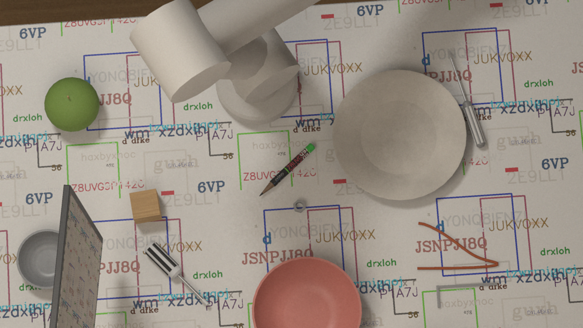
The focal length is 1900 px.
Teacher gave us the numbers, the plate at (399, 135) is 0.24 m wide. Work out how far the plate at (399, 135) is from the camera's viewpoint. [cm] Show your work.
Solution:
Physical size = 24.0 cm (as stated)
Opposite edges: (334, 118), (464, 151)
Apparent size = sqrt((464 - 334)**2 + (151 - 118)**2) = 134 px
Depth = focal length * physical size / apparent size = 1900 * 24.0 / 134 = 340.3 cm
